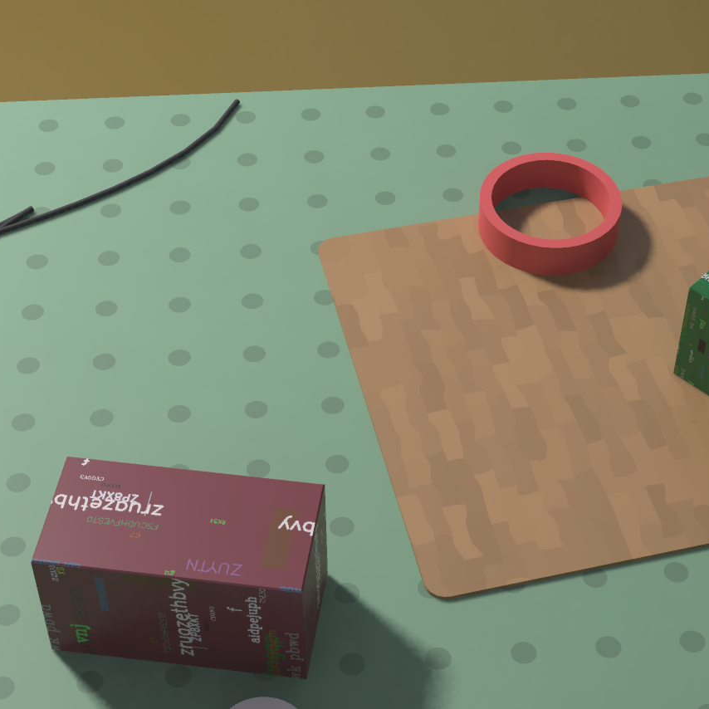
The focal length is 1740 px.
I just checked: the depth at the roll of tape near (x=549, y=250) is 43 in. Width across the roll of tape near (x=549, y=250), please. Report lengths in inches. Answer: 3.6
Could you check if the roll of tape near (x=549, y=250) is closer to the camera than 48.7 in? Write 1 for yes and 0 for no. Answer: 1
